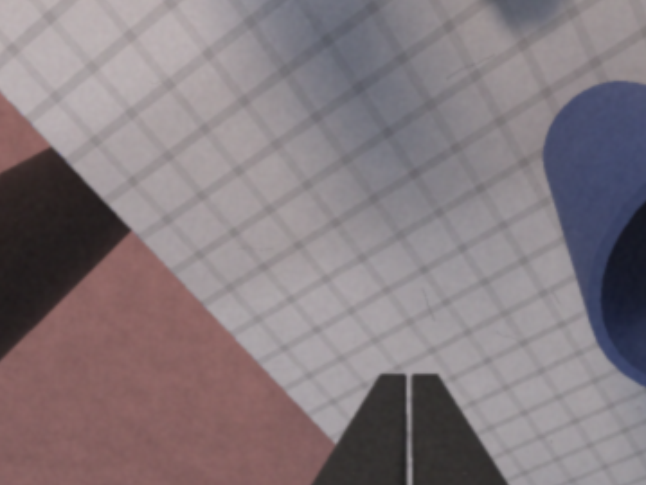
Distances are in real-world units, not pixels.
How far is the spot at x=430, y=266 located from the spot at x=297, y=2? 10.8 cm
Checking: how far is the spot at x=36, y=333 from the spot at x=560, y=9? 147.3 cm
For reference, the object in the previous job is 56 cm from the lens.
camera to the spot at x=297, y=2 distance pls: 20.4 cm
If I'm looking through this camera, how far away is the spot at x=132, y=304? 137.2 cm
